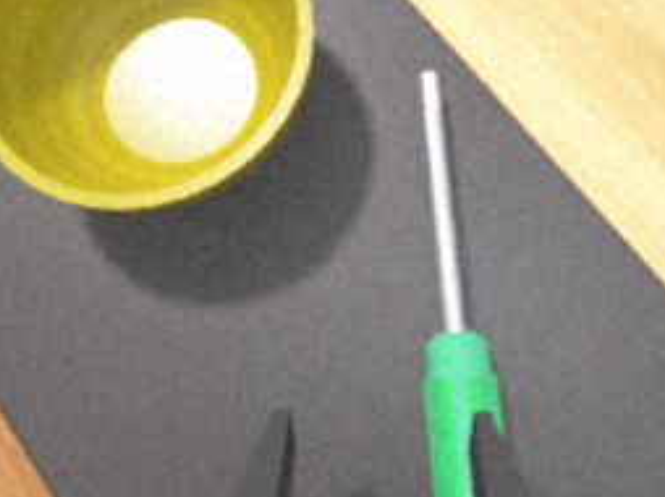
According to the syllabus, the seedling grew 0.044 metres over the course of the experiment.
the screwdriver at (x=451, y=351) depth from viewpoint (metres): 0.14
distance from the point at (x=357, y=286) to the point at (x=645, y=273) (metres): 0.07
